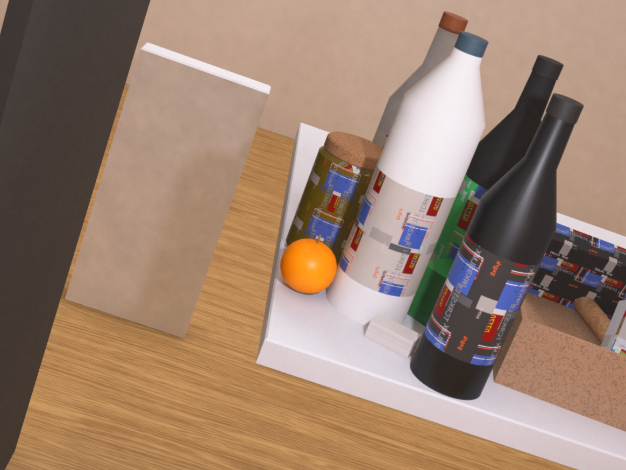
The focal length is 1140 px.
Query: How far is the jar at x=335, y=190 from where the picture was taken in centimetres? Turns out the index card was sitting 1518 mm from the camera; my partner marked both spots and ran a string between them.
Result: 125.7 centimeters
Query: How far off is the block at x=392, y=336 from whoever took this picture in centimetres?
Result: 114.9 centimeters
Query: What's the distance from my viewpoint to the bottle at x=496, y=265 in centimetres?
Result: 105.6 centimeters
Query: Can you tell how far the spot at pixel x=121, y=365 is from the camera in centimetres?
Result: 249.3 centimeters
